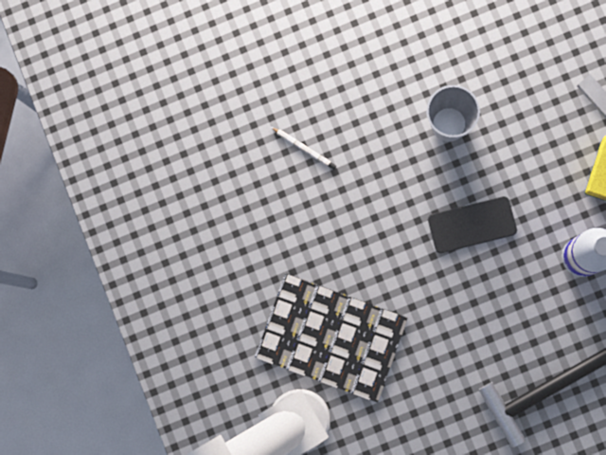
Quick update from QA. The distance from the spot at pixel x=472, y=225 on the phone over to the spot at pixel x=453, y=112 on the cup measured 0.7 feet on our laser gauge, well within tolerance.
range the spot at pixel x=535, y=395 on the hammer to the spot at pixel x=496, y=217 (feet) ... 1.1
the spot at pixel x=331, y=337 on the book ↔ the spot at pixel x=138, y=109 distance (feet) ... 1.9
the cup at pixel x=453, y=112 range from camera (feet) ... 6.7
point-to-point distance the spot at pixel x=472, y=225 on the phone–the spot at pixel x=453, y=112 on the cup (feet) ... 0.7
